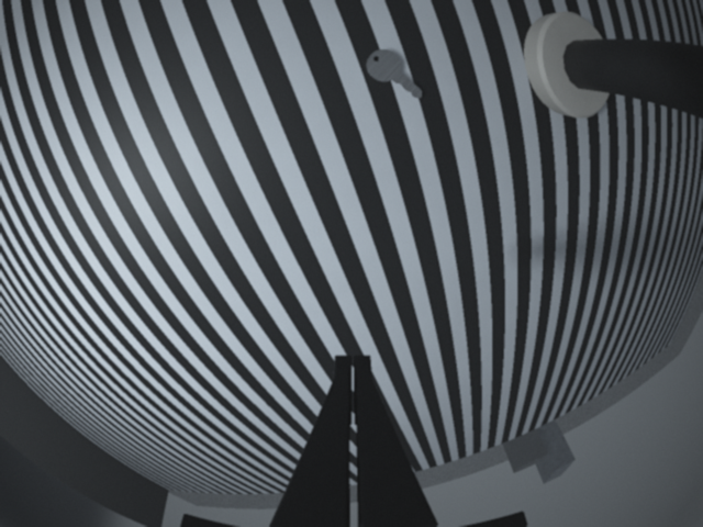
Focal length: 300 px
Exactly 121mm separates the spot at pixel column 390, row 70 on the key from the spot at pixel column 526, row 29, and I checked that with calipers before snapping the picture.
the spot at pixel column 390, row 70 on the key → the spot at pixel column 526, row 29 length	121mm
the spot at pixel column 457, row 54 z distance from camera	168mm
